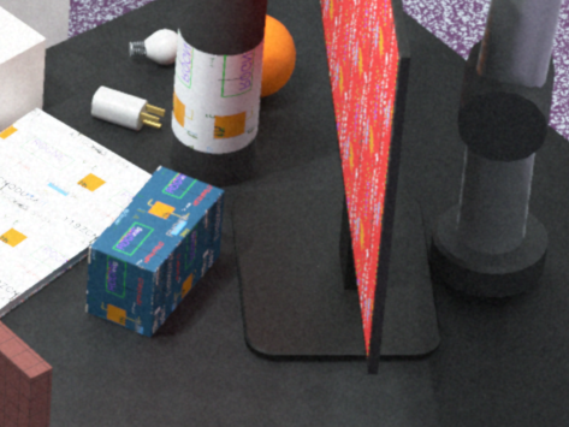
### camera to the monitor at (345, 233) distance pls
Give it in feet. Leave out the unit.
16

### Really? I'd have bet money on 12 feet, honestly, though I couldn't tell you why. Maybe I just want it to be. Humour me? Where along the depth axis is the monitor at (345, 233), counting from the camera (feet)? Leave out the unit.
16

